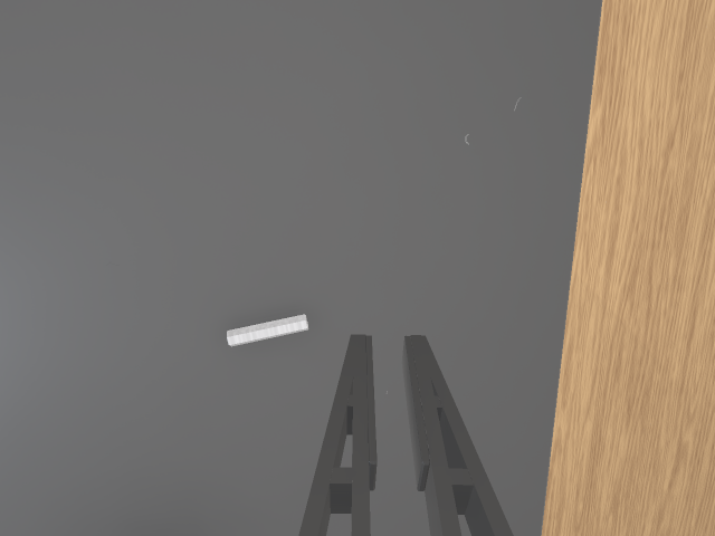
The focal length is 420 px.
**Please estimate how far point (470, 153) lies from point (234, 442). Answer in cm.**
Around 14.8 cm.

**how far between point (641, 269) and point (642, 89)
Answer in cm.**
Around 43.7 cm.

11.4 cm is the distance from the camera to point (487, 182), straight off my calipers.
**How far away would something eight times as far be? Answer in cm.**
91.2 cm.

